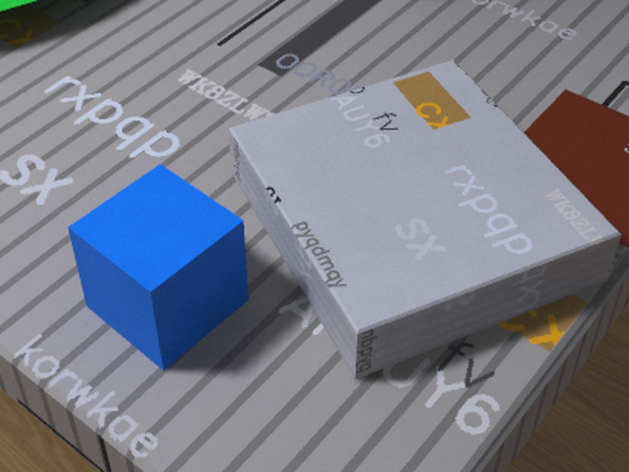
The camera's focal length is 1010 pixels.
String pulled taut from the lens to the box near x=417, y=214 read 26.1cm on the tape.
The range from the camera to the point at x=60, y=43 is 34.3cm.
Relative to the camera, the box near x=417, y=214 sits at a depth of 26.1cm.
